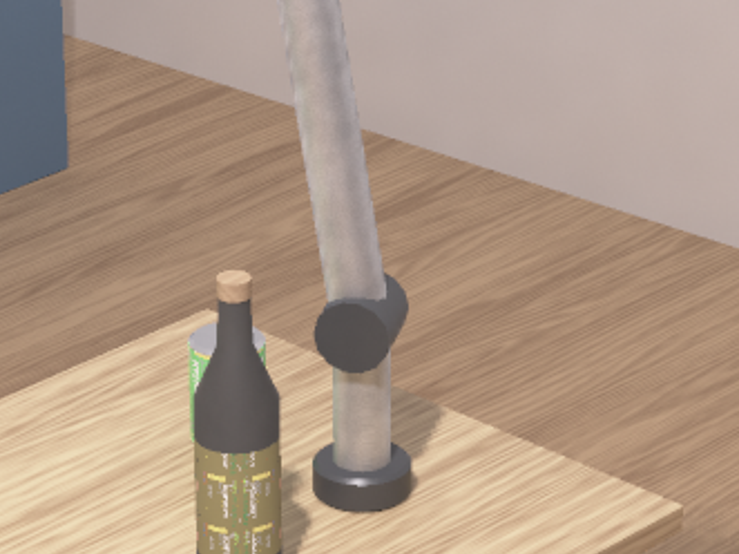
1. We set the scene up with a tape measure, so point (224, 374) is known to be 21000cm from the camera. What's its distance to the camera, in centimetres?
About 311cm, going by the photo. Is 21000cm a typo?
